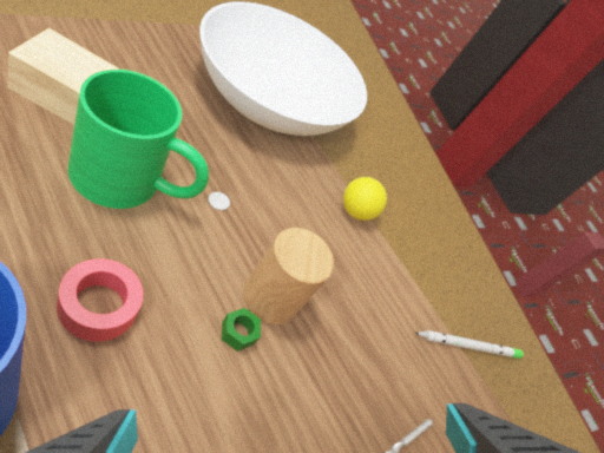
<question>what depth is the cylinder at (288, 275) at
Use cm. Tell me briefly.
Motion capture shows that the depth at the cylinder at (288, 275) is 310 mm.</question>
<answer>The cylinder at (288, 275) has a depth from the camera of 31 cm.</answer>
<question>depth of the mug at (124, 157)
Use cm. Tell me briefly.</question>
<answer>Along the camera's viewing axis, the mug at (124, 157) is 31.5 cm out.</answer>
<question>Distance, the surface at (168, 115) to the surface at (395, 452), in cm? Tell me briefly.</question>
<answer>As the crow flies, the surface at (168, 115) to the surface at (395, 452) is 27.1 cm.</answer>
